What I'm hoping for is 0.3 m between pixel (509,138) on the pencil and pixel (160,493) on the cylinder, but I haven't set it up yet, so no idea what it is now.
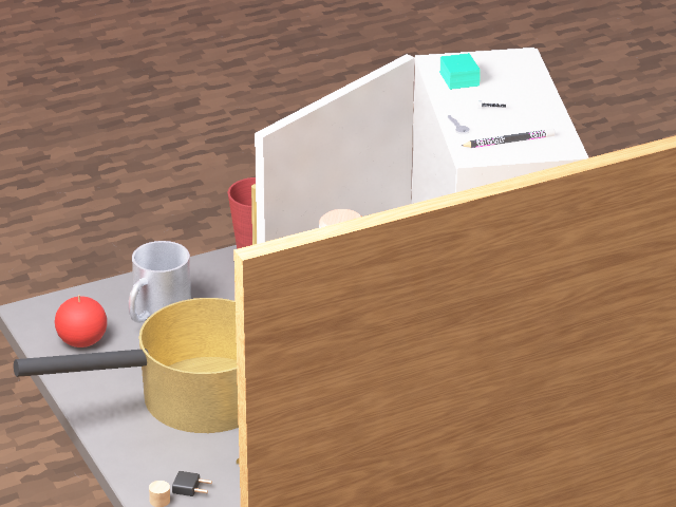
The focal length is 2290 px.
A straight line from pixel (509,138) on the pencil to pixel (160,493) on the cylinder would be 0.6 m long.
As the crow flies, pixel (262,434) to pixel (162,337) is 0.7 m.
